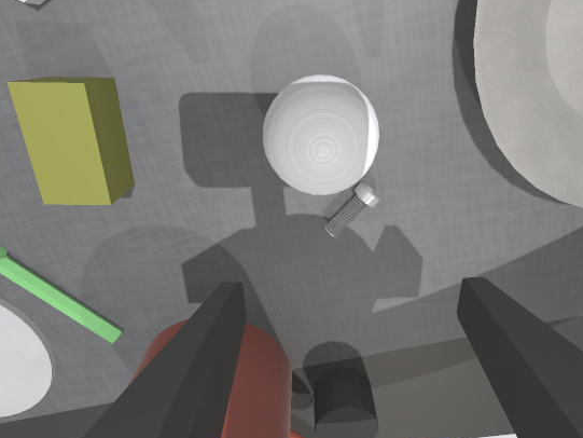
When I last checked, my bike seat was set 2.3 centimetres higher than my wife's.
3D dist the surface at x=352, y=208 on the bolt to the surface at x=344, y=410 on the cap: 11.2 centimetres.
